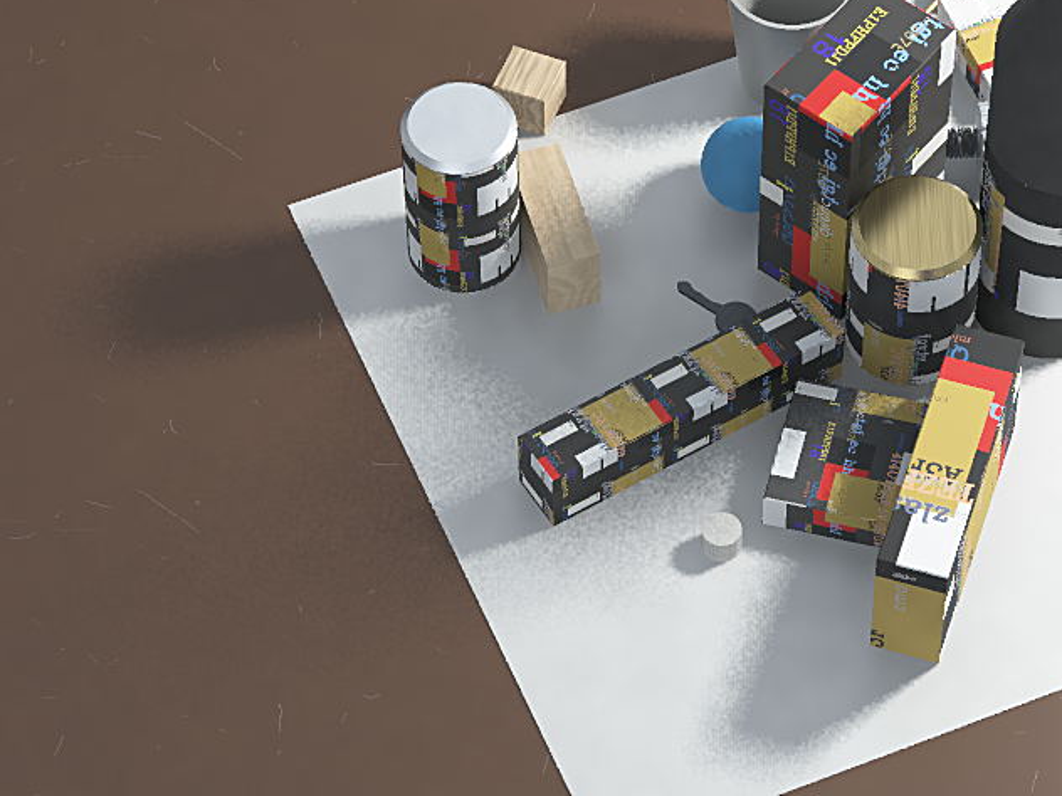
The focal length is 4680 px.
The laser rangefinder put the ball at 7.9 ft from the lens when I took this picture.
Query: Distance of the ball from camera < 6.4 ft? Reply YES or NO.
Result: NO
